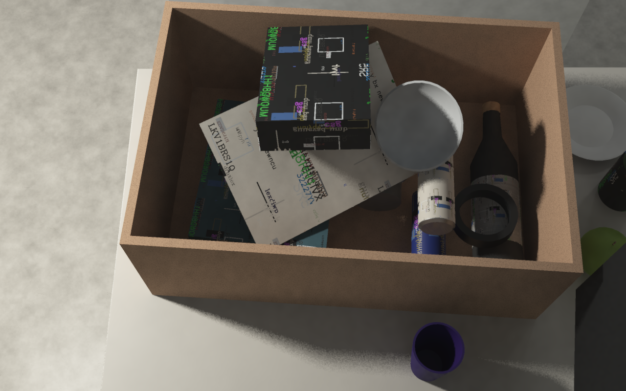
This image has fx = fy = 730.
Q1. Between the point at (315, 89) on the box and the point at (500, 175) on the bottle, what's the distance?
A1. About 0.34 metres, straight-line.

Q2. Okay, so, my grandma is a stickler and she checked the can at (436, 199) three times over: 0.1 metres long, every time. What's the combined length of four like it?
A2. That would be 0.4 metres.

